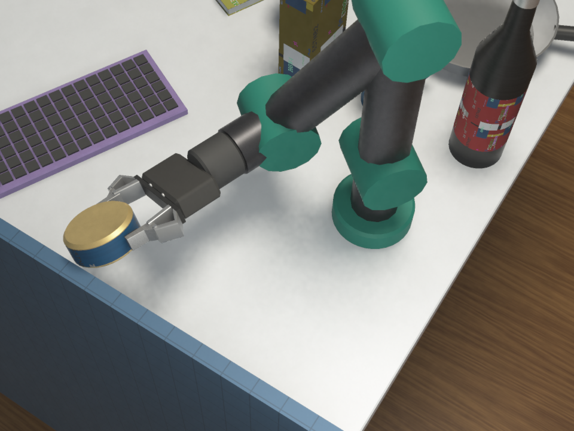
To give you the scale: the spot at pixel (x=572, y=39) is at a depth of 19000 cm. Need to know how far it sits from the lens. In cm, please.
That 19000 cm doesn't fit this picture. I'd estimate 131.6 cm.
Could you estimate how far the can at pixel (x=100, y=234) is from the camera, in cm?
99 cm
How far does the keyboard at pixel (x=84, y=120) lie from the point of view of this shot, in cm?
124.4 cm
